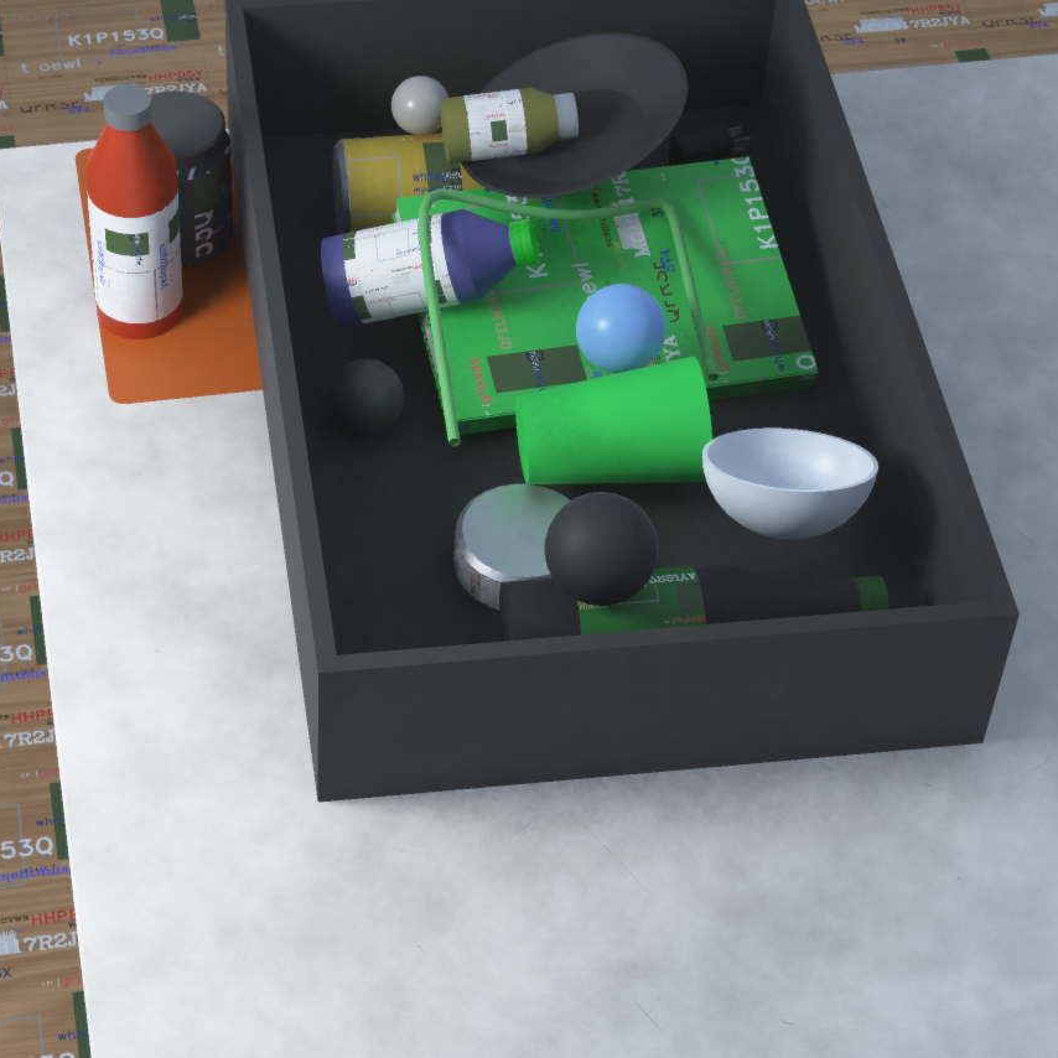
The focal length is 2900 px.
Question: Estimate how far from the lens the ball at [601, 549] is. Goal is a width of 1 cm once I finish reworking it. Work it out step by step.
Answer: Real span ≈ 6.5 cm
Edges: (545, 548), (657, 548)
Apparent span = 657 − 545 = 112 px
Distance from the camera = focal length × real span ÷ apparent span = 2900 × 6.5 ÷ 112 = 168.3 cm
